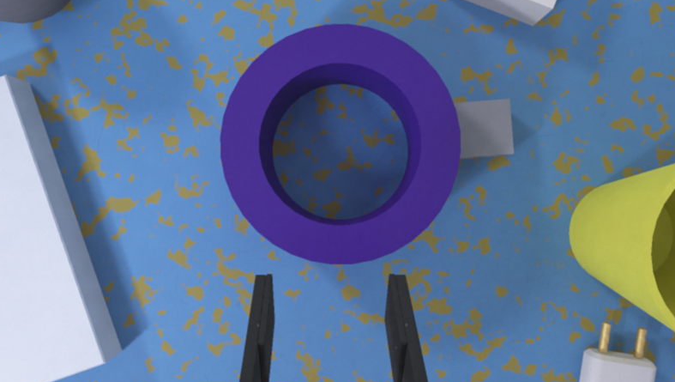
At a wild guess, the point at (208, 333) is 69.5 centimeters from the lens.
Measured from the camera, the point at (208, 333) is 28.8 centimeters away.
